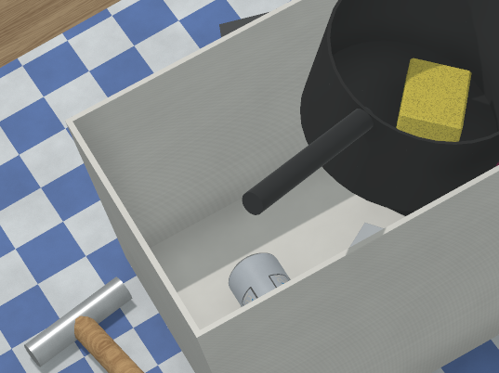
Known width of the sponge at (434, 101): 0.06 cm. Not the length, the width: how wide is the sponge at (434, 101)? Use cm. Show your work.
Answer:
0.06 cm can't be right, so I'll go by the picture.
Distance ≈ 269.0 cm
Edge pixels: (403, 95), (465, 107)
Apparent size = sqrt((465 - 403)^2 + (107 - 95)^2) = 63 px
Focal length ≈ 2910 px
Real size = distance * apparent size / focal length = 269.0 * 63 / 2910 = 5.8 cm
